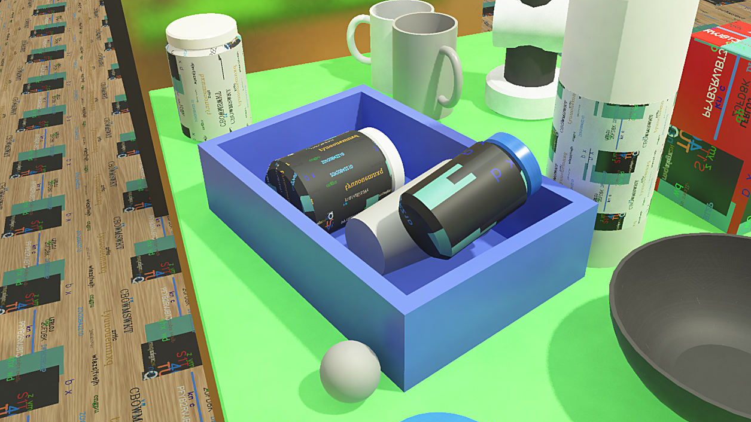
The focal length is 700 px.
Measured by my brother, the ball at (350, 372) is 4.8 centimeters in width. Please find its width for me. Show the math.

True span ≈ 4.8 cm (from the question)
Answer: 4.8 cm
